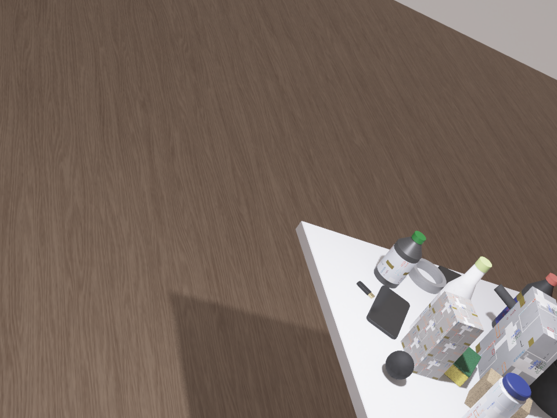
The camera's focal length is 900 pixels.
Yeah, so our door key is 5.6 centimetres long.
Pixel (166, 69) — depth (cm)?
Somewhere near 382 centimetres.
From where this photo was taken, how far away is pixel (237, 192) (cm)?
That's 337 centimetres.
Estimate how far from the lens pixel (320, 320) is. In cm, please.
I'd say 303 centimetres.
